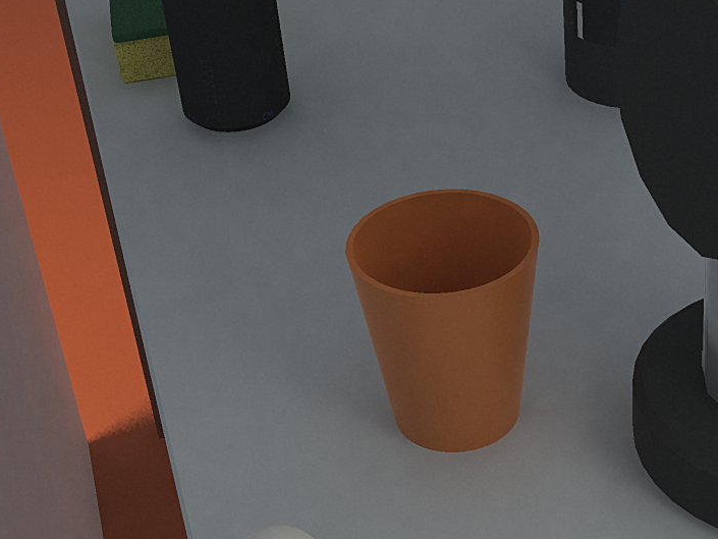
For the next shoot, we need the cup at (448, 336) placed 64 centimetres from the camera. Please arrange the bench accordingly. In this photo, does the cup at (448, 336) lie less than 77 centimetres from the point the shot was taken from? yes
